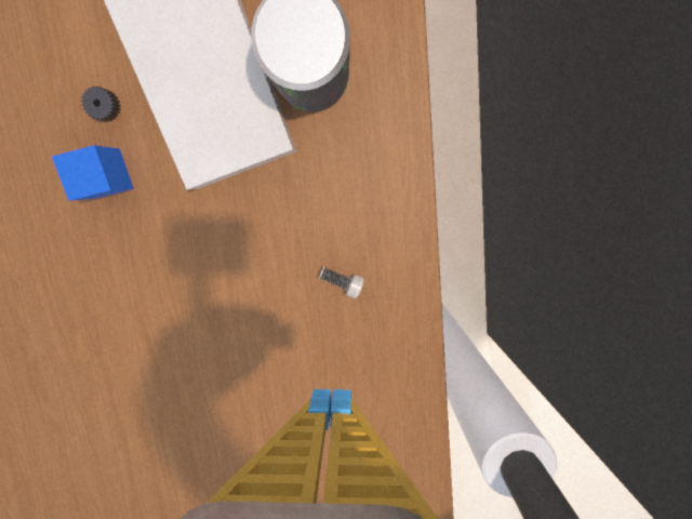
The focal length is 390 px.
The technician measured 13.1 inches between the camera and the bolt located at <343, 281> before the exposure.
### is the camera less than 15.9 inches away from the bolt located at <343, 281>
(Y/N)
Y

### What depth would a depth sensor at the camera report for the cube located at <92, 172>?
roughly 11.6 inches

